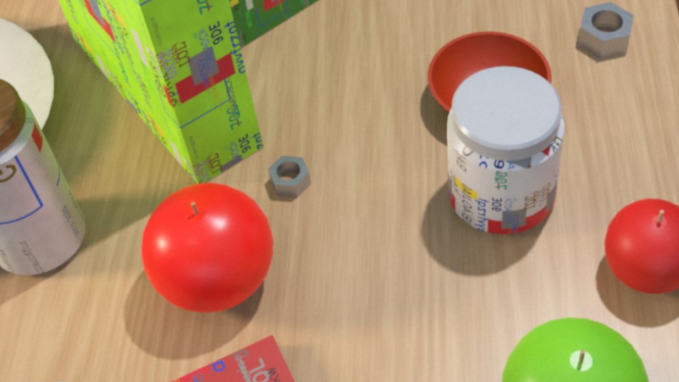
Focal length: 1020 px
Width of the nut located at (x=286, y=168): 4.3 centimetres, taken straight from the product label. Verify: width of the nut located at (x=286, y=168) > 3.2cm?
yes

